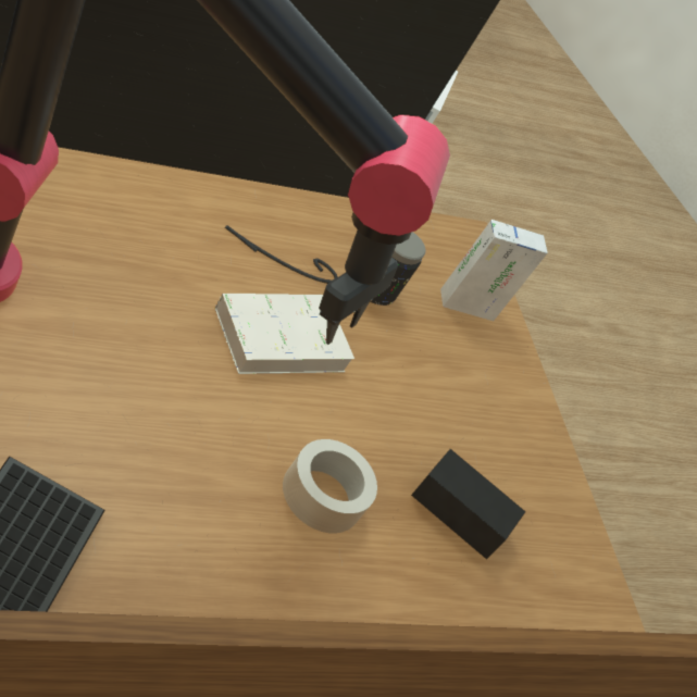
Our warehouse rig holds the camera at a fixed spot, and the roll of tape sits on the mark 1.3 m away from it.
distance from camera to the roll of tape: 1.3 m.
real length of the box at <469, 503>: 0.1 m.
